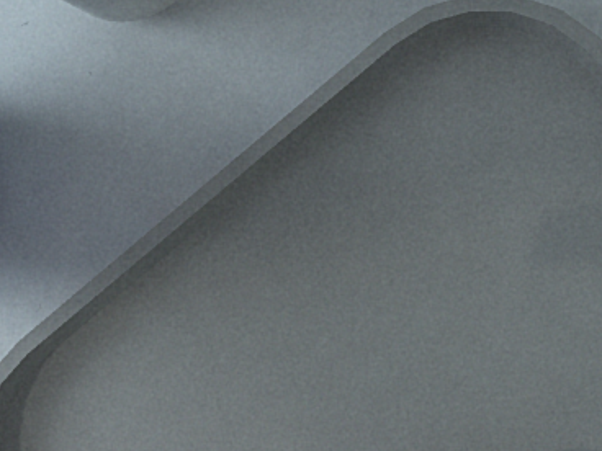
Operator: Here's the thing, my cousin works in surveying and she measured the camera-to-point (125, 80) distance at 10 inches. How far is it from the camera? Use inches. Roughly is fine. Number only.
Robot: 10
